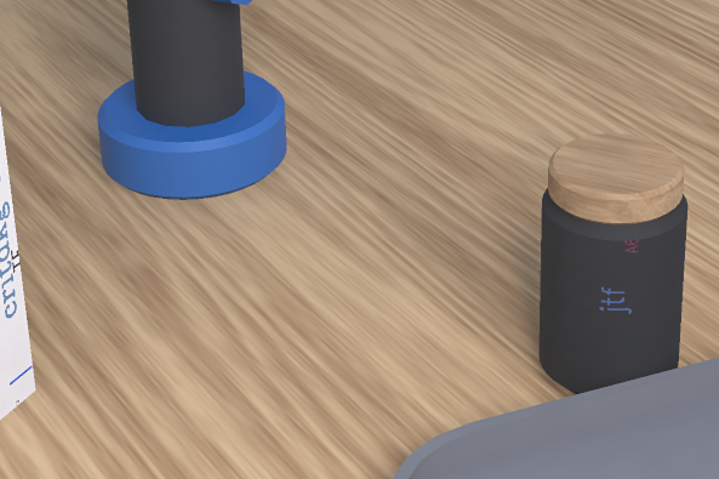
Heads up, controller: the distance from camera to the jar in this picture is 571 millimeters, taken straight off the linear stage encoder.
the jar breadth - 48 millimeters
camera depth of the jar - 571 millimeters
